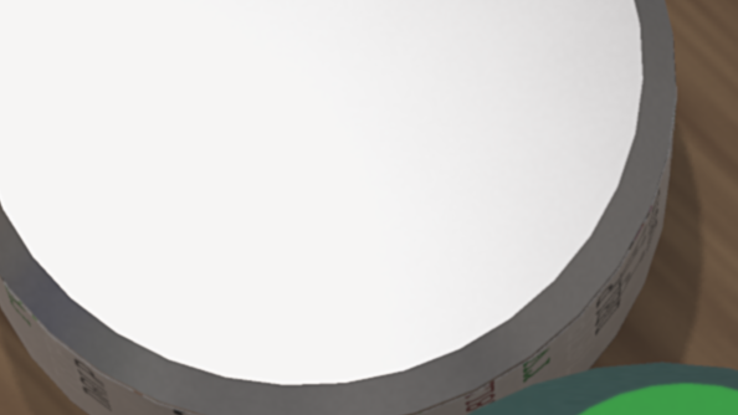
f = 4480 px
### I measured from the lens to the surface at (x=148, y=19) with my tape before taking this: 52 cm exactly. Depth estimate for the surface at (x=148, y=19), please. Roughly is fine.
52 cm

